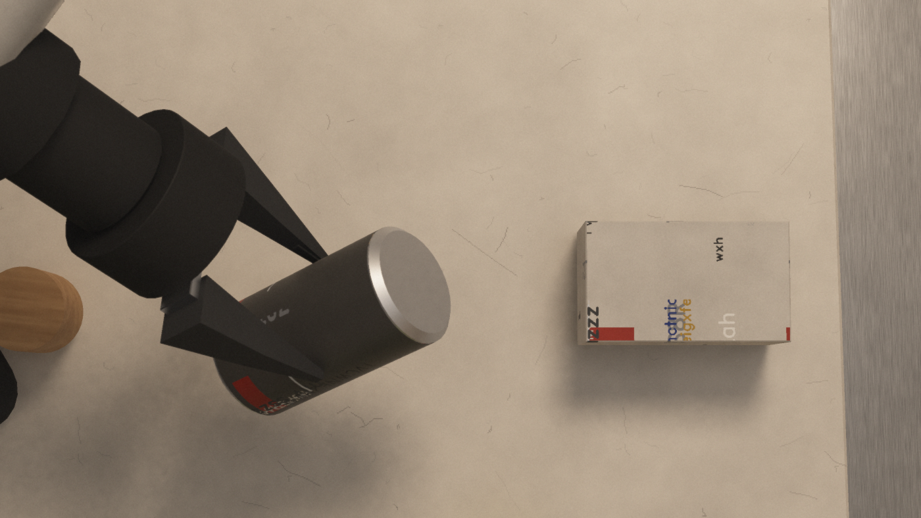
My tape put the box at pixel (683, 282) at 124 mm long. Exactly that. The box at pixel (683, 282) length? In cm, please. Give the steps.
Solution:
Real size = 12.4 cm (your figure)
There's nothing to calculate: the length is 12.4 cm.
